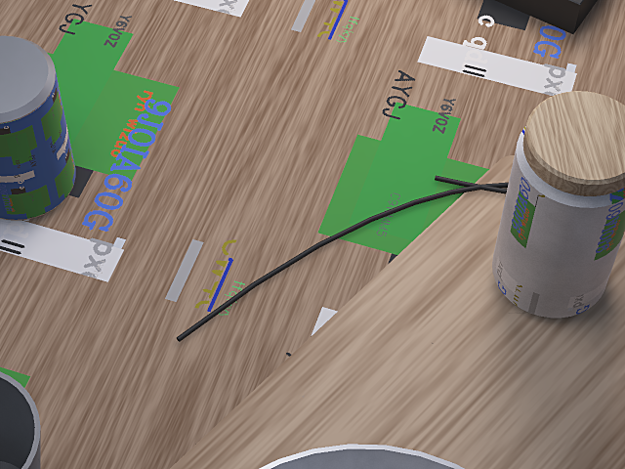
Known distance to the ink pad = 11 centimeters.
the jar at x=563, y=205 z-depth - 80 centimeters
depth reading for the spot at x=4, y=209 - 93 centimeters
